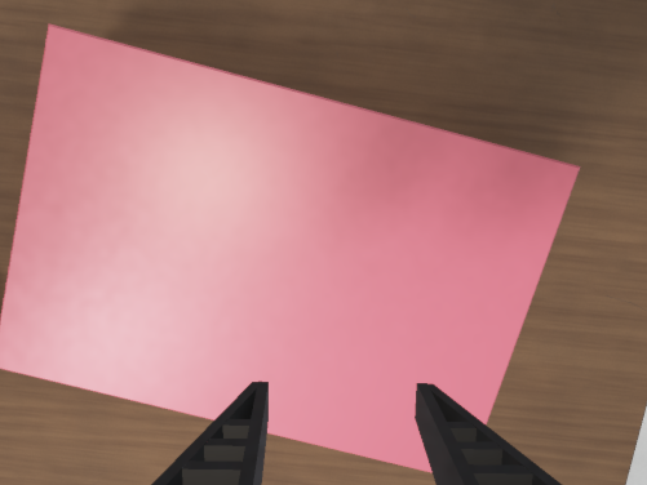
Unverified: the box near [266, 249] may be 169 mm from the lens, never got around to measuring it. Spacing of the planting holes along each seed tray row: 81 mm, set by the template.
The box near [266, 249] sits 222 mm from the camera.
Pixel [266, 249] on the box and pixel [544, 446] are 191 mm apart.
